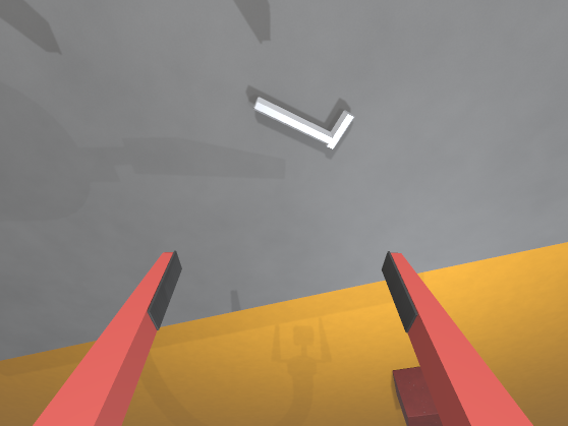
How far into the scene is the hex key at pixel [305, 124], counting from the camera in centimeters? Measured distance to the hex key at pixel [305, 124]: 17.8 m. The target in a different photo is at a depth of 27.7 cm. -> That 17.8 m doesn't fit this picture. I'd estimate 17.8 cm.
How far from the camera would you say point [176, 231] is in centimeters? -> 24.1 cm
